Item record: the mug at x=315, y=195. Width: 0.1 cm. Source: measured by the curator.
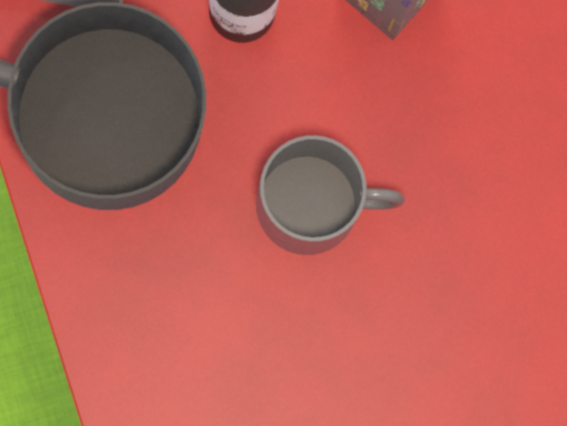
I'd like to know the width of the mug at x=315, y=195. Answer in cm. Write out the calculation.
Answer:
0.1 cm can't be right, so I'll go by the picture.
Distance: about 230.8 cm
Edges: (261, 225), (359, 164)
Span in pixels = sqrt((359 - 261)^2 + (225 - 164)^2) = 115 px
Focal length: about 2700 px
Real span = distance * span in pixels / focal length = 230.8 * 115 / 2700 = 9.8 cm
